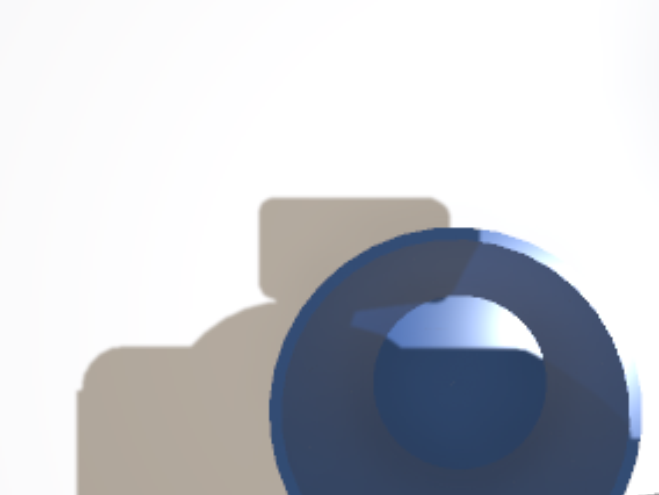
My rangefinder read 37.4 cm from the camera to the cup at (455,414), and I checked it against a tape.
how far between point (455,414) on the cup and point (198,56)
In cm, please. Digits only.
19.5

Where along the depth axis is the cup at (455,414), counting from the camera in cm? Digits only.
37.4

